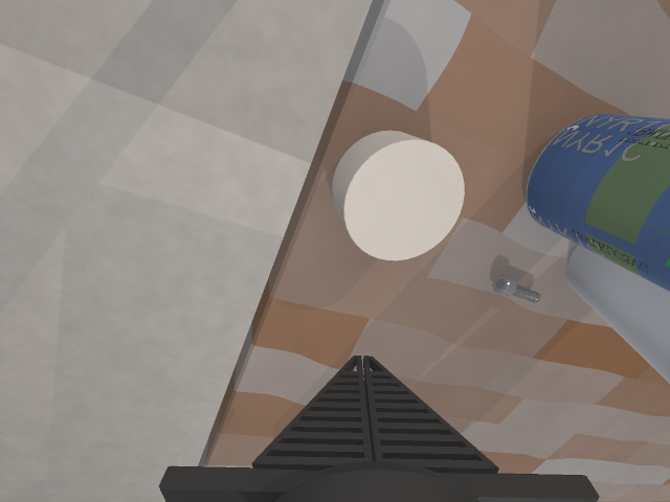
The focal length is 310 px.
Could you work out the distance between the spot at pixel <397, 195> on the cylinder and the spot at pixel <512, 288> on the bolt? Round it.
5 in
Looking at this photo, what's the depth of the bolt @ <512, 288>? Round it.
8 in
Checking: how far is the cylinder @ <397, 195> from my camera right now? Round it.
5 in
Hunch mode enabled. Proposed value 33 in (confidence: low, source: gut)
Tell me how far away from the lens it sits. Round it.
5 in
